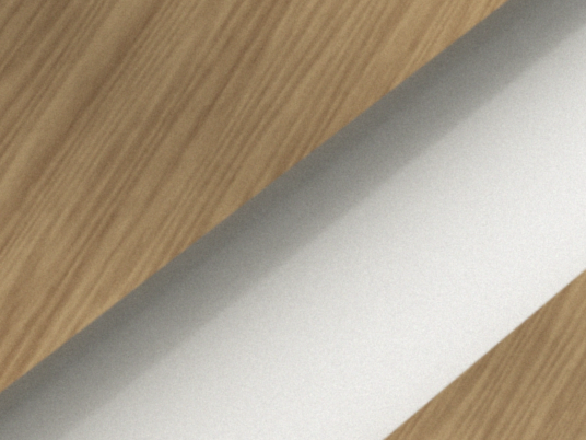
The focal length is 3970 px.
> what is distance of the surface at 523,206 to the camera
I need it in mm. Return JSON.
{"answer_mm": 910}
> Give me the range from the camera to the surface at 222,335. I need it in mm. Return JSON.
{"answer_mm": 867}
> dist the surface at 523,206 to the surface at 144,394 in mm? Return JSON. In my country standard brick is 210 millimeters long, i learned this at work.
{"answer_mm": 109}
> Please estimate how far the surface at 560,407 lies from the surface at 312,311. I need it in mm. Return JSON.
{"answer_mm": 397}
